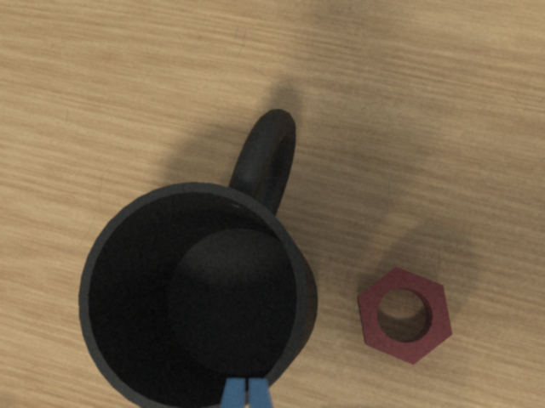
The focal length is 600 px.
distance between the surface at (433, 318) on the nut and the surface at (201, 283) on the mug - 9.5 centimetres
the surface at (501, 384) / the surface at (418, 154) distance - 9.8 centimetres
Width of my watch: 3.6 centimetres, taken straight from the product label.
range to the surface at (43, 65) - 28.3 centimetres
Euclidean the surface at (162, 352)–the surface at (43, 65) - 15.4 centimetres
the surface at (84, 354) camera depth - 25.7 centimetres
